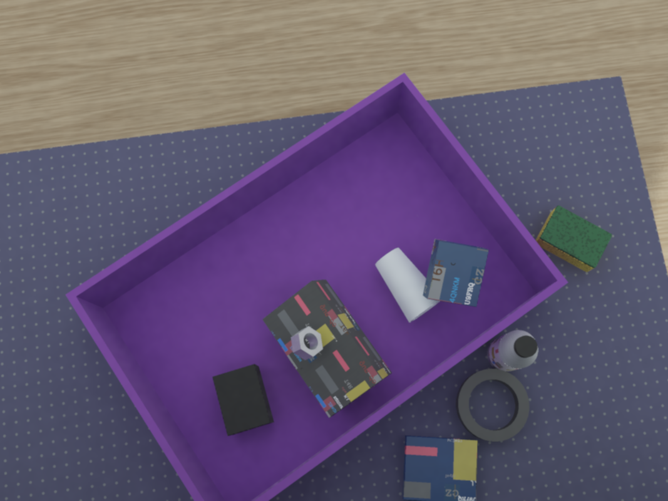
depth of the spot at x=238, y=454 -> 1099mm
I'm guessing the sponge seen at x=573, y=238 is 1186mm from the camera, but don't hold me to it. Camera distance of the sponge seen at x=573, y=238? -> 1126mm
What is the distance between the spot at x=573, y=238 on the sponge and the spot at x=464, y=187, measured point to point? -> 189mm
